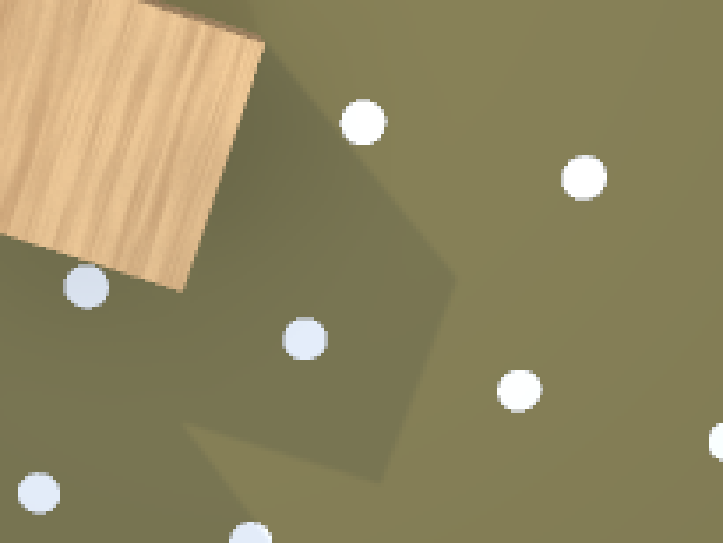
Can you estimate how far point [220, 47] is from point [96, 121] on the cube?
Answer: 2.3 cm
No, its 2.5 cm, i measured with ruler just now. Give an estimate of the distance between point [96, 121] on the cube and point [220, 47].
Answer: 2.5 cm
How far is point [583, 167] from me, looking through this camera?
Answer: 27 cm
